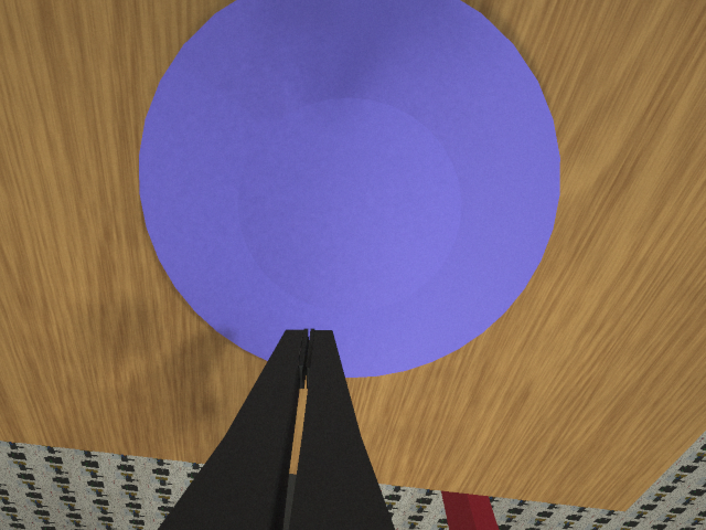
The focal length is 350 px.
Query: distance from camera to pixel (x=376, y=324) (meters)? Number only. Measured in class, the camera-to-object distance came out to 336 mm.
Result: 0.336
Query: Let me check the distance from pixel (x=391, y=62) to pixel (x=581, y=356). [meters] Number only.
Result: 0.343
